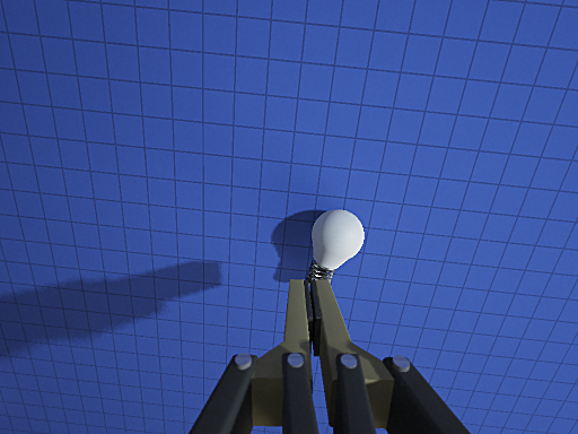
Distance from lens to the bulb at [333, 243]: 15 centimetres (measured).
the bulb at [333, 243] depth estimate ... 15 centimetres
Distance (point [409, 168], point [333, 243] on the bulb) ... 7 centimetres
